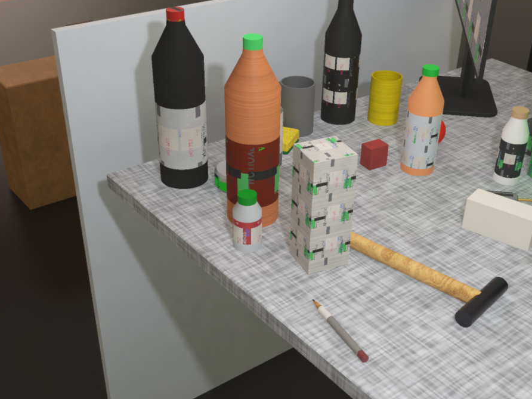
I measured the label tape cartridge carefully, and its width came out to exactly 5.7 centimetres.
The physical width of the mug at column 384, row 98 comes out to 6.3 centimetres.
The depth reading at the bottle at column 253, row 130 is 113.1 centimetres.
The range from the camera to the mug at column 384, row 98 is 155.3 centimetres.
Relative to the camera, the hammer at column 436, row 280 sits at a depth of 109.1 centimetres.
